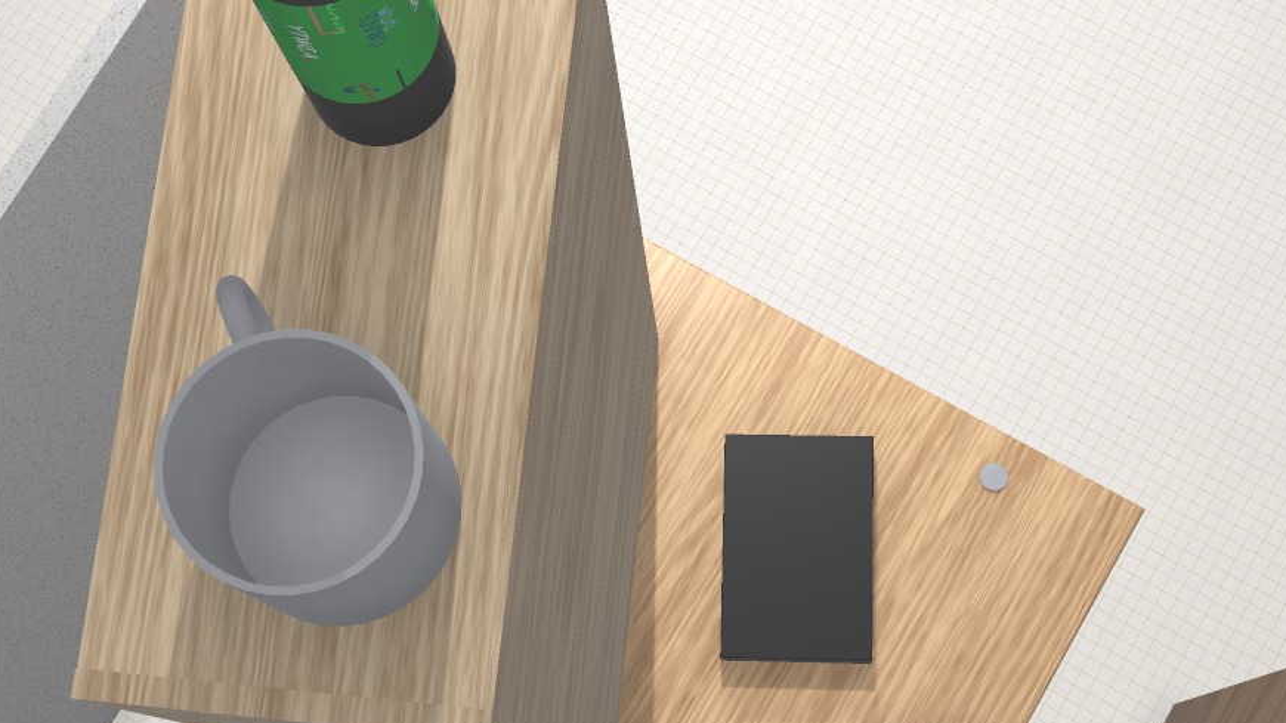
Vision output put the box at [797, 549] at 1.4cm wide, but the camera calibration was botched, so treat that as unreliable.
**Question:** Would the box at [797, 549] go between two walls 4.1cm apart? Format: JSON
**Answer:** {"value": false}

